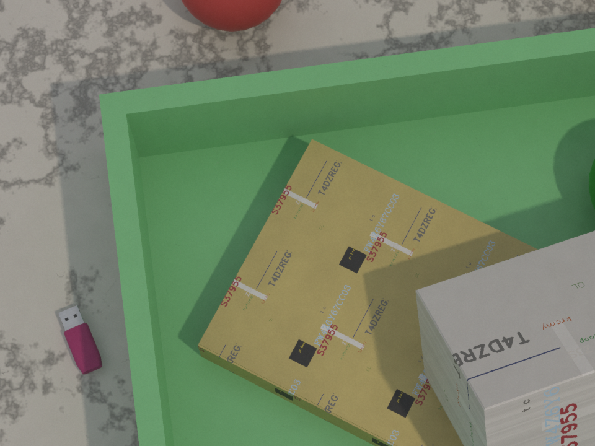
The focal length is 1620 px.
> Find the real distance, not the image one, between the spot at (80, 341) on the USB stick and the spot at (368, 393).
They're about 16.9 centimetres apart.
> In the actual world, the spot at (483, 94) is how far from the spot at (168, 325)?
Estimated: 22.8 centimetres.
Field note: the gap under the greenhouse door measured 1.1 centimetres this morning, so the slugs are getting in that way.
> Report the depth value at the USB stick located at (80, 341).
Around 93.3 centimetres.
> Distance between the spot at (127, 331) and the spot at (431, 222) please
Looks like 18.7 centimetres.
